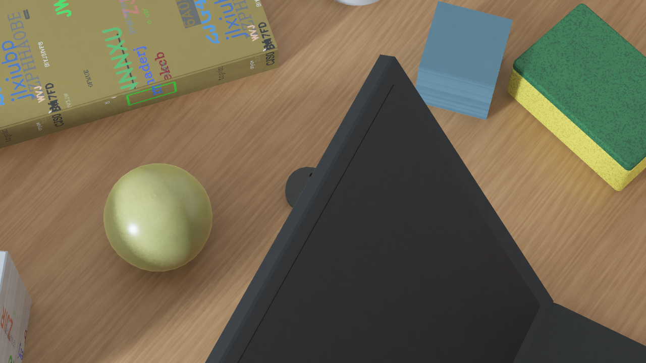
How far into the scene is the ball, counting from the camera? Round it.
77 cm.
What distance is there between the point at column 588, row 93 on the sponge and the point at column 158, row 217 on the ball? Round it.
24 cm.
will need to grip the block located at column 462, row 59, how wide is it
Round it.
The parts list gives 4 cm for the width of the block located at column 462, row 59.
4 cm.
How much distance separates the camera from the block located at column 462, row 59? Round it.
78 cm.
